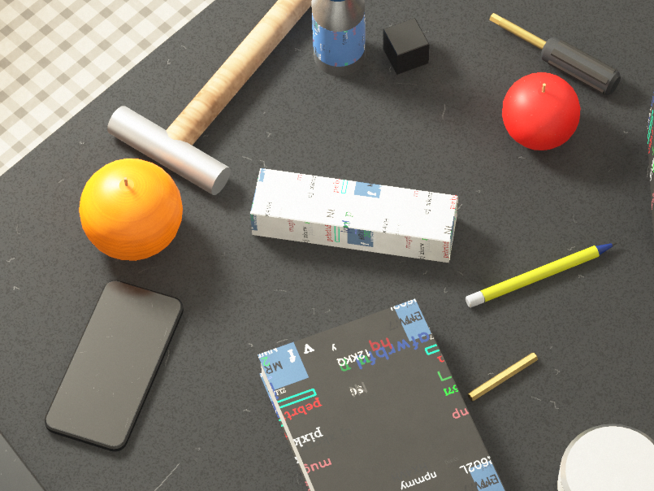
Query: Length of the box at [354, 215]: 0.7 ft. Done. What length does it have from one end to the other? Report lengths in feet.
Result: 0.7 ft
